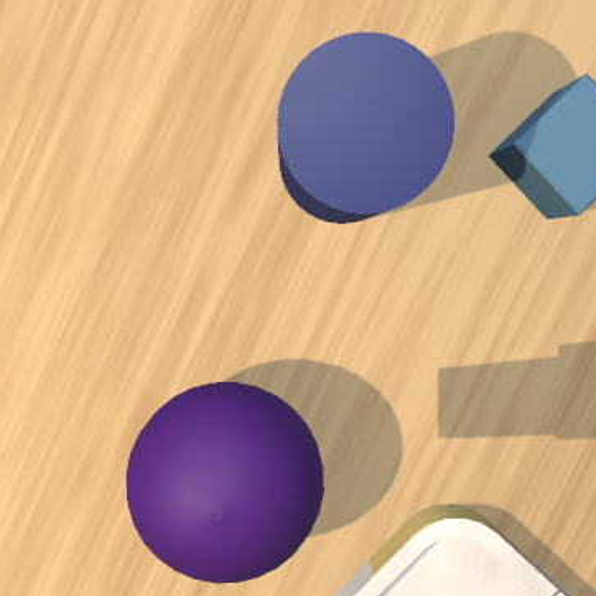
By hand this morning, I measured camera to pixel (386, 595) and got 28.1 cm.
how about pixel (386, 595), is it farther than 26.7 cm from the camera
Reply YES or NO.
YES
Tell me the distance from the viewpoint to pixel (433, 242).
Approximately 27.6 cm
